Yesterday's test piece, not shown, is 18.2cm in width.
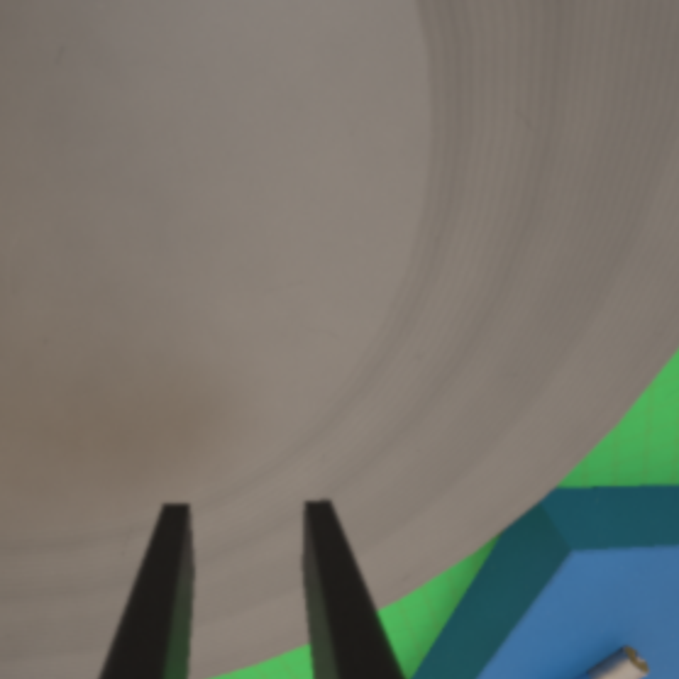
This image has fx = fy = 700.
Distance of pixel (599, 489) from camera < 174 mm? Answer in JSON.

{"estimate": false}

